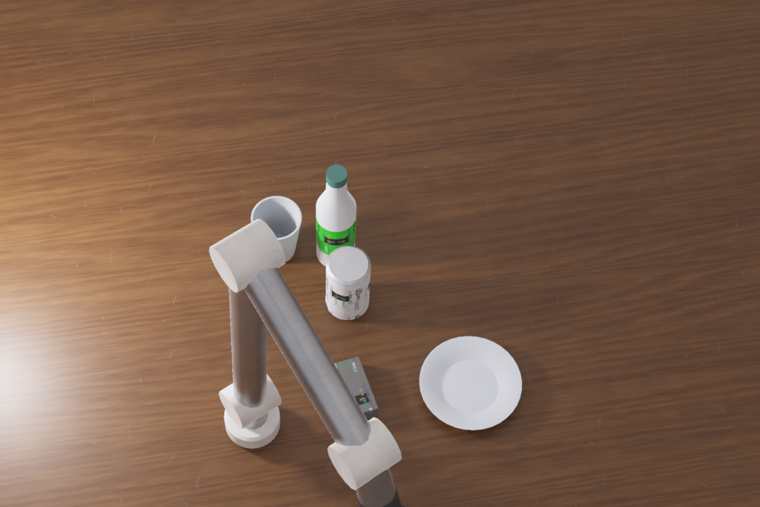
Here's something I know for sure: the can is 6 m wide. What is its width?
That 6 m doesn't fit this picture. I'd estimate 6 centimeters.
